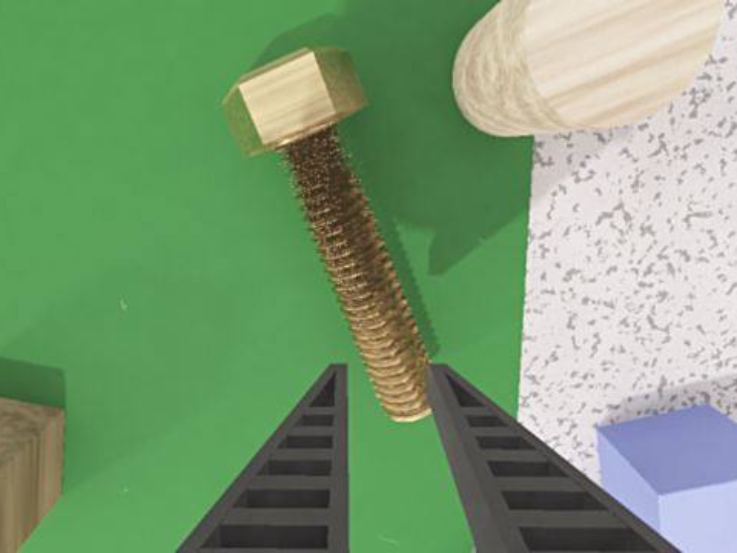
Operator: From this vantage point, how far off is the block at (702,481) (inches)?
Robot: 5.3 inches
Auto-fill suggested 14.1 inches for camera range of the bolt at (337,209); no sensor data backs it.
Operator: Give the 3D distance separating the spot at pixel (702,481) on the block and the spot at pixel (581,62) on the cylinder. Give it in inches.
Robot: 5.1 inches
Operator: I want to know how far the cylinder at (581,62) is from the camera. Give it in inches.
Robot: 3.1 inches
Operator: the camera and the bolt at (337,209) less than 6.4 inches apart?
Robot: yes
